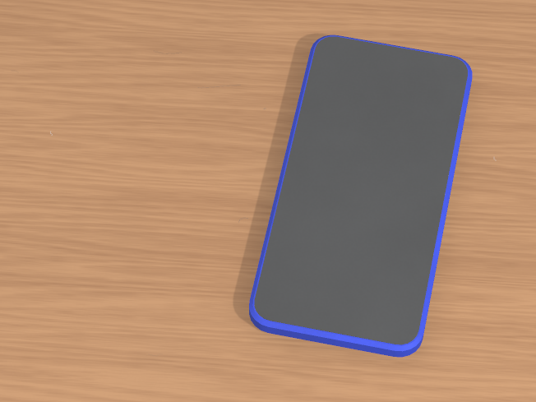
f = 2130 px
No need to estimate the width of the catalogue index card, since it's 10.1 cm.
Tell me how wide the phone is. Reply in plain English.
The phone has a width of 6.9 cm.

